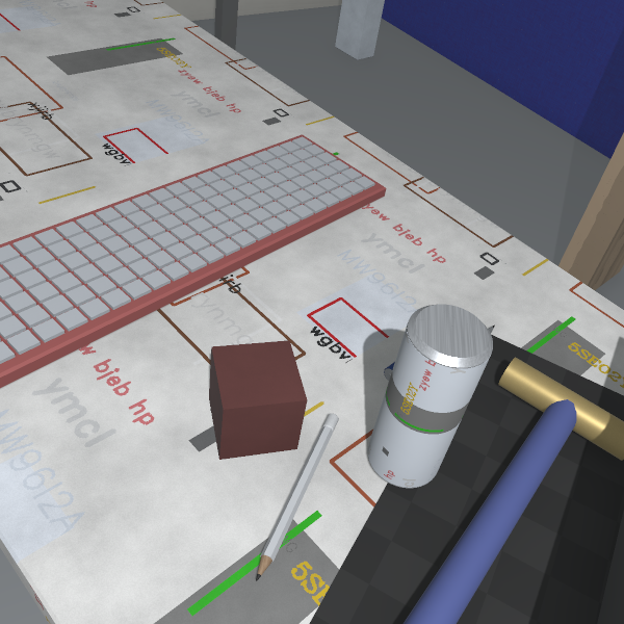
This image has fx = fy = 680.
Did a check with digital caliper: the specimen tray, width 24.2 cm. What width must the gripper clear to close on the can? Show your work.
Distance from the camera ~ 42.6 cm
Edges: (388, 383), (465, 409)
Apparent span = sqrt((465 - 388)**2 + (409 - 383)**2) = 81 px
Real span = distance from the camera * apparent span / focal length = 42.6 * 81 / 680 = 5.1 cm
